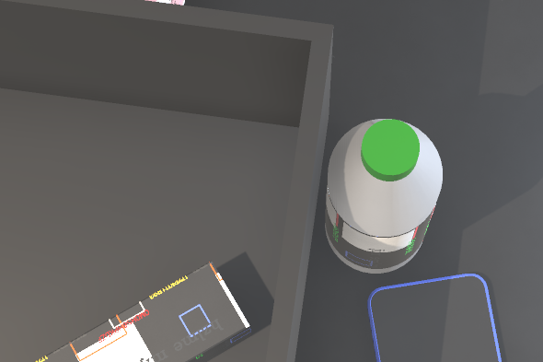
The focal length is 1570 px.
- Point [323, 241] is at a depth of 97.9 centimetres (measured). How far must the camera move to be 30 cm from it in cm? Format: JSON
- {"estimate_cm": 67.9}
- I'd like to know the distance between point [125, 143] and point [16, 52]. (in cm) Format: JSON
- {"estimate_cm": 10.3}
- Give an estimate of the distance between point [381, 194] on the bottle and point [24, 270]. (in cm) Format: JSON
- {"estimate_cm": 26}
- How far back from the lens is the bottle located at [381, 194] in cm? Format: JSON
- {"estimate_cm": 83.1}
